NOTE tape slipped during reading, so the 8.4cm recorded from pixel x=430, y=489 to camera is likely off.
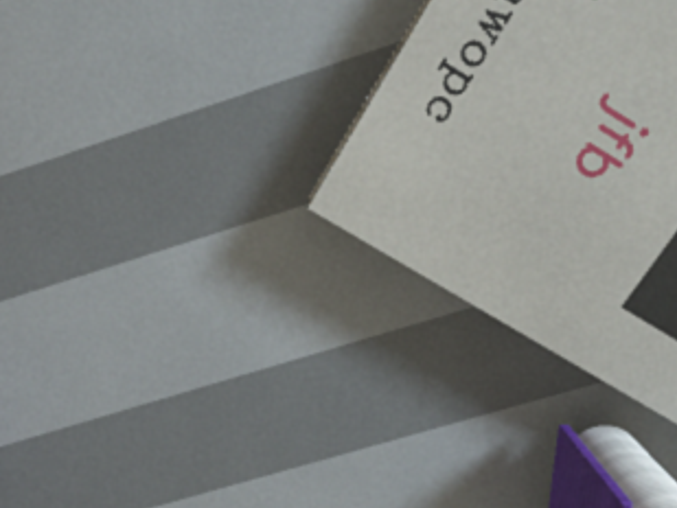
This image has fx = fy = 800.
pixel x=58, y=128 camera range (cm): 10.3
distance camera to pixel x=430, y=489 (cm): 11.6
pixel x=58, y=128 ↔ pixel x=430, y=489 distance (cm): 7.2
